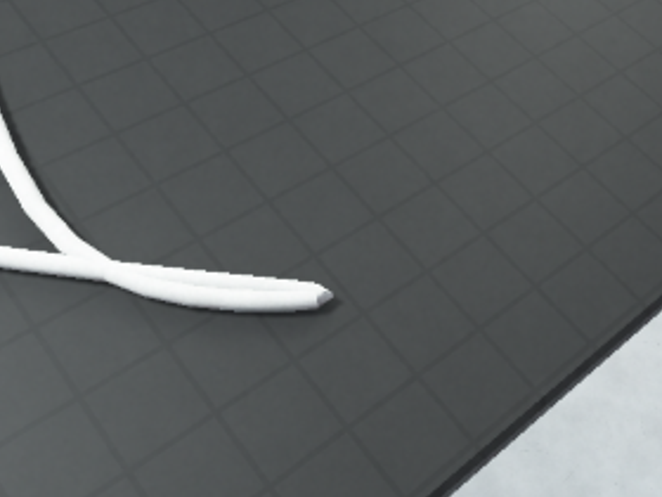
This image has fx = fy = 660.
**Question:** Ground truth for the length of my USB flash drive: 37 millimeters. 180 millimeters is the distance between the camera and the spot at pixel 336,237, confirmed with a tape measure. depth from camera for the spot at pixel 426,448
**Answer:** The depth is 150 millimeters.

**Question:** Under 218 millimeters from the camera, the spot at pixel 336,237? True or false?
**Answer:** true

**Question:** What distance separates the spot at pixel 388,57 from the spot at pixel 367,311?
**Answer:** I get 91 millimeters.

